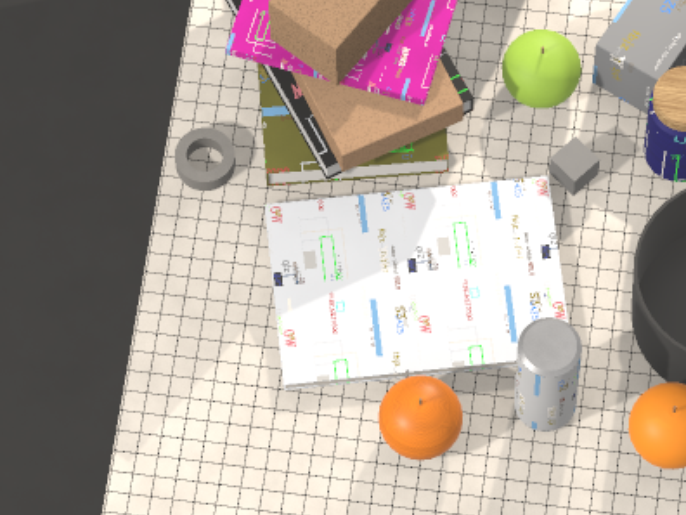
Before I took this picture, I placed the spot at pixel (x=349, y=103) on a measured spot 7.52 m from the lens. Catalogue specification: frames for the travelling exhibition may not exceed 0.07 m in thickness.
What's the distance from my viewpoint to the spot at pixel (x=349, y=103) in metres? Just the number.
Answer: 7.52
